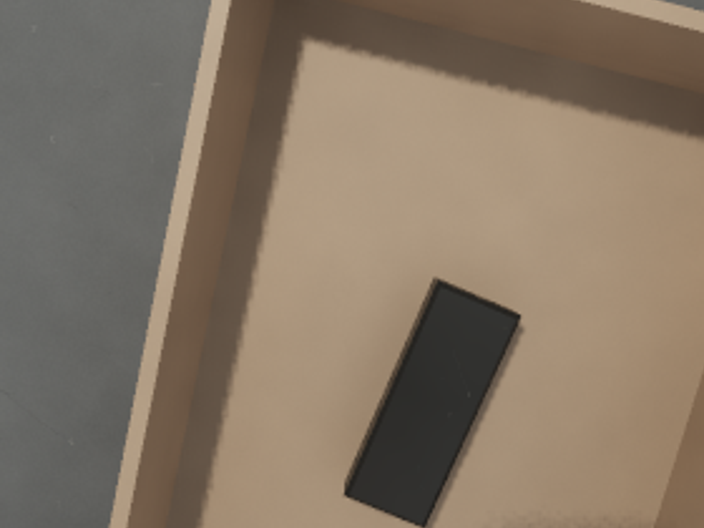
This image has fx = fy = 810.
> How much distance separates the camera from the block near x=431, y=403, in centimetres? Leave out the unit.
22.7
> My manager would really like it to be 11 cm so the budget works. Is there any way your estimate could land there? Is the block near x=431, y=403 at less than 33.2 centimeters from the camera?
yes
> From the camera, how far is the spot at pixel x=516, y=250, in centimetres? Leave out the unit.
24.1
